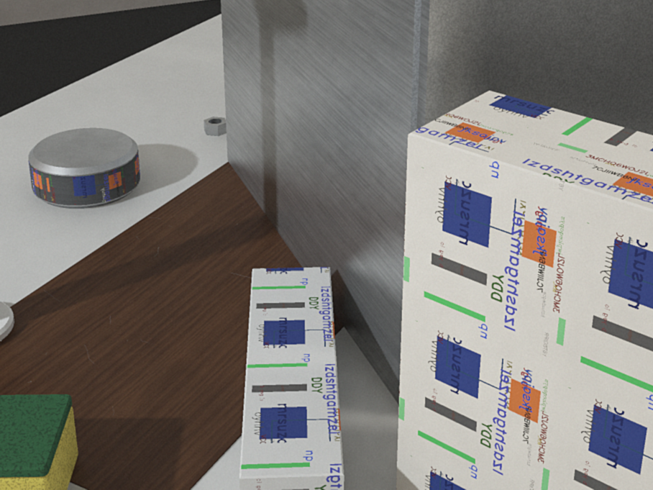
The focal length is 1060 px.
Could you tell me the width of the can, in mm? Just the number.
83
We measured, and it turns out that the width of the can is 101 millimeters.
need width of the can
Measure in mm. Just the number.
101
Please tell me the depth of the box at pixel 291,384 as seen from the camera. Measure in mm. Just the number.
675
